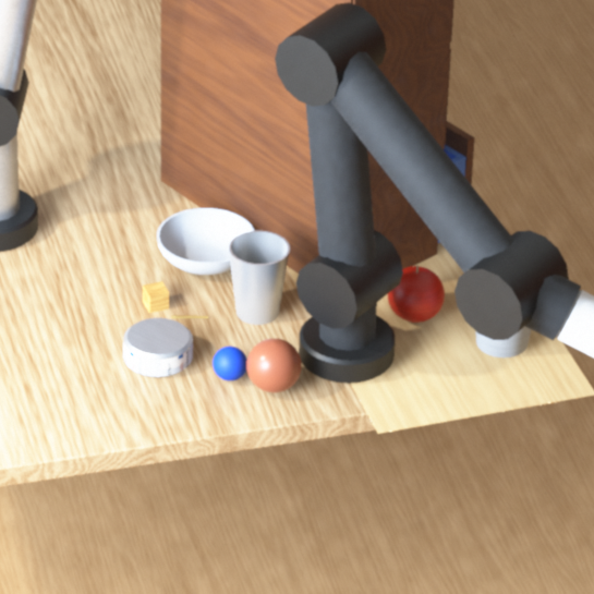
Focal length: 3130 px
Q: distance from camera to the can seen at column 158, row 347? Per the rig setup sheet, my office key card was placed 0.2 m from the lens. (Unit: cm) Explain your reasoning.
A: Real size ≈ 8.4 cm
Endpoints: (123, 347), (192, 347)
Size in pixels = 192 − 123 = 69 px
Depth = focal length × real size ÷ size in pixels = 3130 × 8.4 ÷ 69 = 381.0 cm
